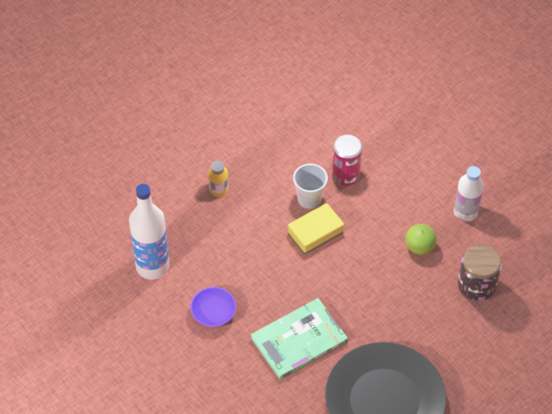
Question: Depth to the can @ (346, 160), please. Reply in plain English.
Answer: Estimated at 11 feet.

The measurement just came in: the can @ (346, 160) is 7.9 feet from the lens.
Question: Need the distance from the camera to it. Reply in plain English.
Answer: According to the information above, 7.9 feet.

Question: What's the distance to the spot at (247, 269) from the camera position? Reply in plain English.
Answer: That's 7.8 feet.

